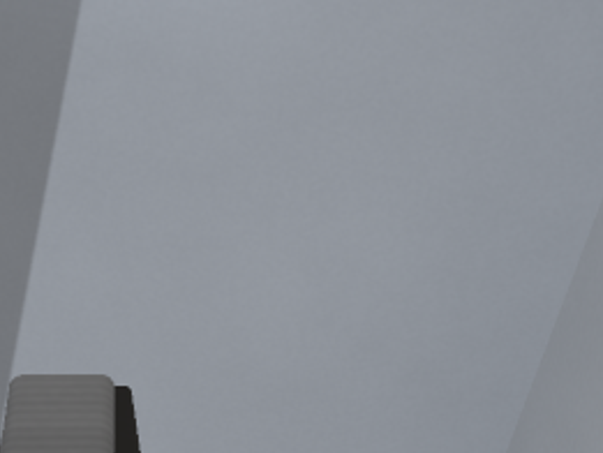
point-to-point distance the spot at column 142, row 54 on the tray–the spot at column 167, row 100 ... 0.7 centimeters
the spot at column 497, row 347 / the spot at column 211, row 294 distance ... 4.2 centimeters
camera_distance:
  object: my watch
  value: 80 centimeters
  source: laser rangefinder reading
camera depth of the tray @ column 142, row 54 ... 15.3 centimeters
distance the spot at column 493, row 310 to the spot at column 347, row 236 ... 2.4 centimeters
